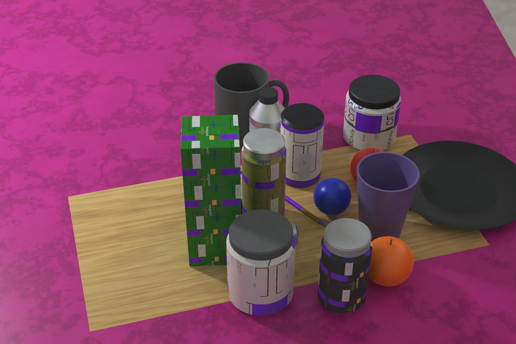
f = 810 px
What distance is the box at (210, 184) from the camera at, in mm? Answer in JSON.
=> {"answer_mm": 1052}
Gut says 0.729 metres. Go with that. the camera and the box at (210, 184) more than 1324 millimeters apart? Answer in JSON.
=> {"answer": false}
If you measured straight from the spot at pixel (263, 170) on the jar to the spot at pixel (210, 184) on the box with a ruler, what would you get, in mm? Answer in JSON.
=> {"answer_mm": 102}
